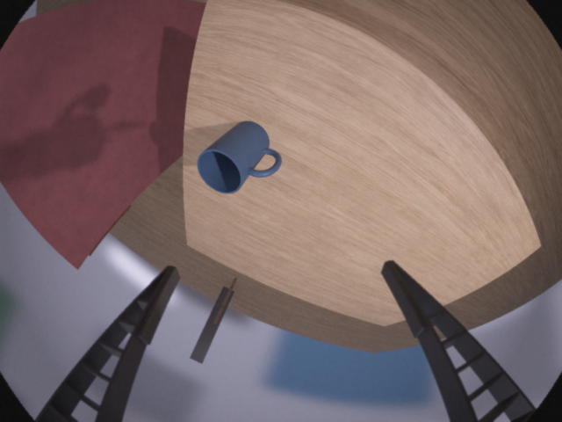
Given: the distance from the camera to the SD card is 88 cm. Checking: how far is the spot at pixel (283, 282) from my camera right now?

I'd estimate 68.5 cm.

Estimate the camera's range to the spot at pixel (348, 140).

The spot at pixel (348, 140) sits about 28.3 cm away.

